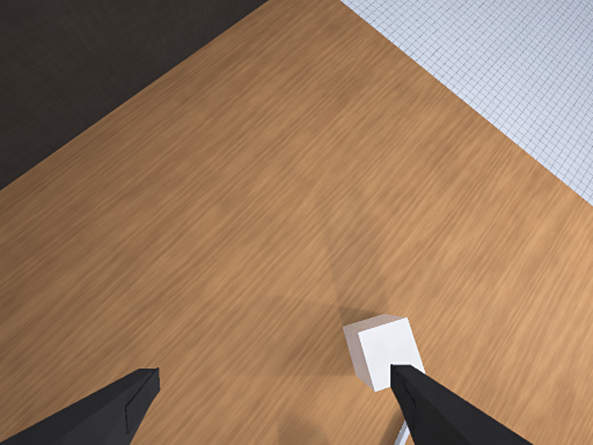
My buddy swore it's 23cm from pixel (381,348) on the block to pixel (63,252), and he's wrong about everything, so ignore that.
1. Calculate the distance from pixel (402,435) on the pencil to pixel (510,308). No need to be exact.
That's roughly 23cm.
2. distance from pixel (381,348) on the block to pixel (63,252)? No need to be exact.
~39cm
